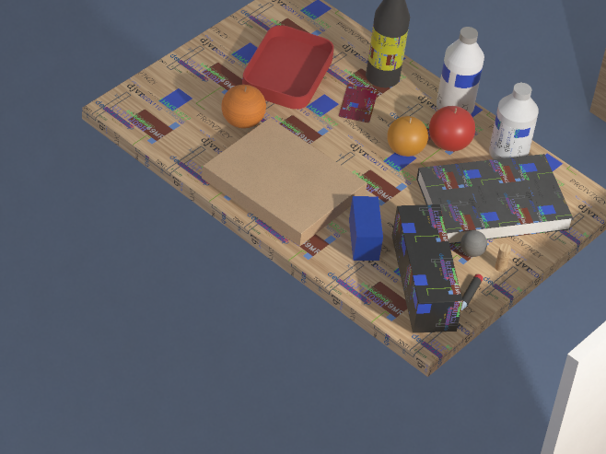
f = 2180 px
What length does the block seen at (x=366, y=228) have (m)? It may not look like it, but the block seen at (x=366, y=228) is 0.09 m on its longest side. 0.09 m.
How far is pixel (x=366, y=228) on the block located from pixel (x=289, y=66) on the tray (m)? Around 0.39 m.
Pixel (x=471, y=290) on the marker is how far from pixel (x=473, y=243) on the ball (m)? Around 0.07 m.
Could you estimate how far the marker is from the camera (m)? Around 2.98 m.
